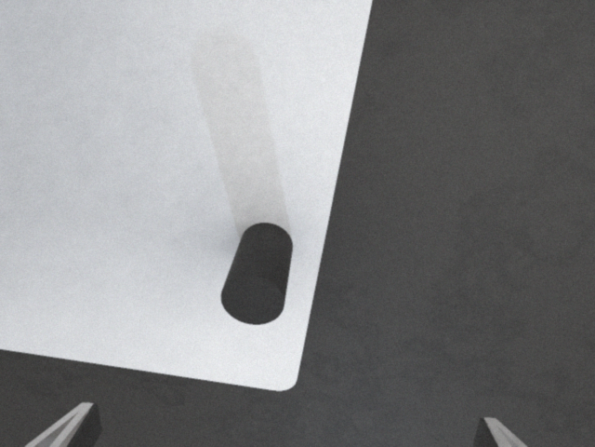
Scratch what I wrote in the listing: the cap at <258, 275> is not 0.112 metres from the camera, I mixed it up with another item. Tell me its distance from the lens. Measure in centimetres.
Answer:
10.3
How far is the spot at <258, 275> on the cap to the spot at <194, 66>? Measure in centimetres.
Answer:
5.8
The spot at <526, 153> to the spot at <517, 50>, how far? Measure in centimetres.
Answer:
2.8
